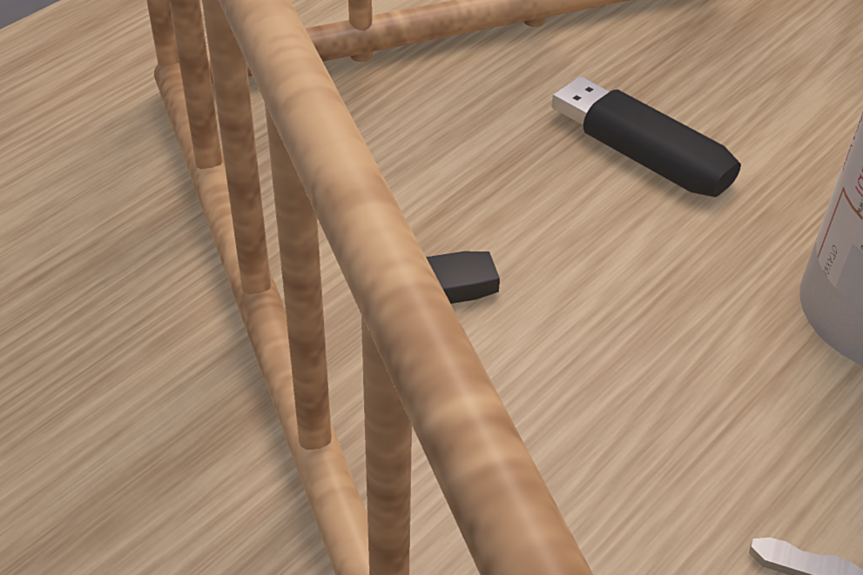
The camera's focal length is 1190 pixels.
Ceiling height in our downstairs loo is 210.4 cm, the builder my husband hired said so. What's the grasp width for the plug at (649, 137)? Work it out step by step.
Depth: about 30.6 cm
Endpoints: (632, 159), (658, 110)
Size in the image = sqrt((658 - 632)^2 + (159 - 110)^2) = 55 px
Real size = depth * size in the image / focal length = 30.6 * 55 / 1190 = 1.4 cm
